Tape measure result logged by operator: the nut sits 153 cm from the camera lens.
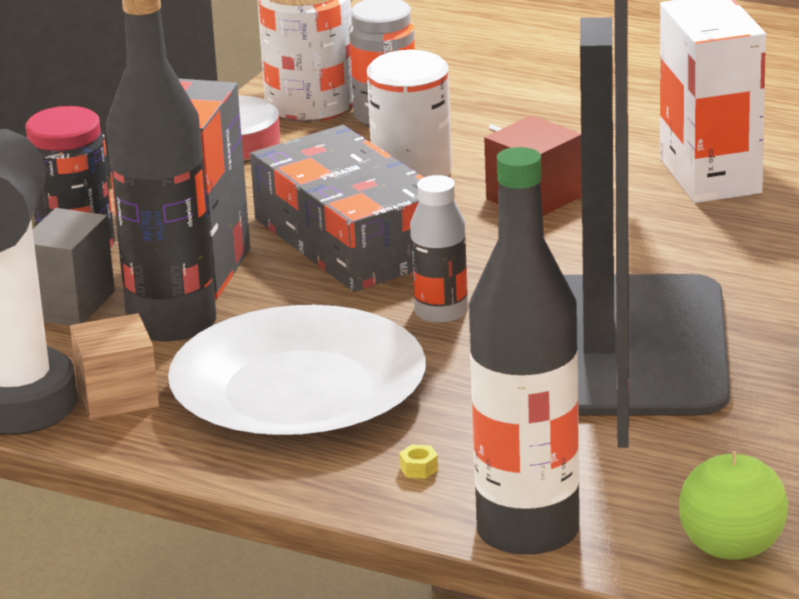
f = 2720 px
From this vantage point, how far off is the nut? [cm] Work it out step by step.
Depth ≈ 153.0 cm (as stated)
No estimate is needed, so the answer is 153.0 cm.
